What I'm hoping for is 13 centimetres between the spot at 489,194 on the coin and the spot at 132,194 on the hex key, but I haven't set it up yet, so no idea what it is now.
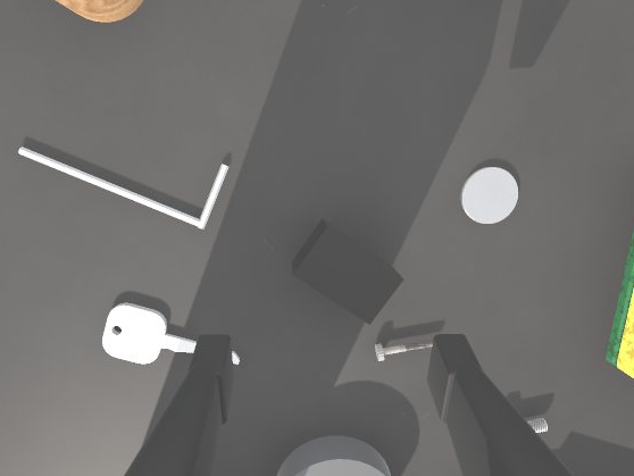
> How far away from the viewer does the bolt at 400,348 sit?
Approximately 20.5 centimetres
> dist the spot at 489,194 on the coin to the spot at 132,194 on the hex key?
Approximately 14.4 centimetres
